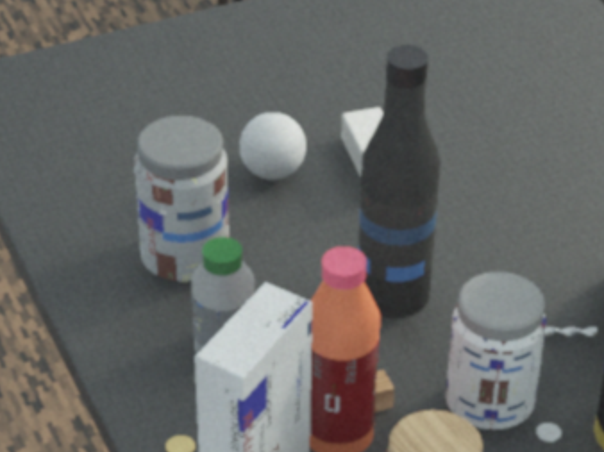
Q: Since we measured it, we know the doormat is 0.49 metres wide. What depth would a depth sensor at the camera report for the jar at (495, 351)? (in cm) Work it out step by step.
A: Actual size ≈ 6.6 cm
Opposite edges: (450, 345), (541, 354)
Size in the image = sqrt((541 - 450)^2 + (354 - 345)^2) = 91 px
Focal length ≈ 1850 px
Distance from the camera = focal length * actual size / size in the image = 1850 * 6.6 / 91 = 134.2 cm
